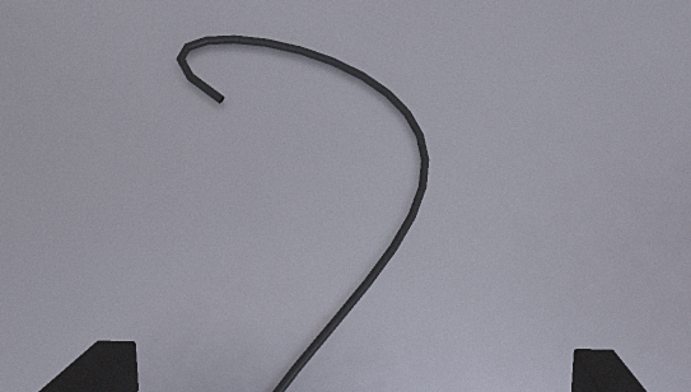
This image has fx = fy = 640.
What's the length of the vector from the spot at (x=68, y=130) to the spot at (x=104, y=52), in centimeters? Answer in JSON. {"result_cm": 3.8}
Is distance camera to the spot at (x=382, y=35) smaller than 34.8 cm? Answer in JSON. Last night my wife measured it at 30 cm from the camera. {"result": true}
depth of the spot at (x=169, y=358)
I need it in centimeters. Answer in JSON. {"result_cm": 24.9}
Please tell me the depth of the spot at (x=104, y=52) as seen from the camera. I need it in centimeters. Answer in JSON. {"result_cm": 28}
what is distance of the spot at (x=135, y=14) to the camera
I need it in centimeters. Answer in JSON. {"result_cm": 28.6}
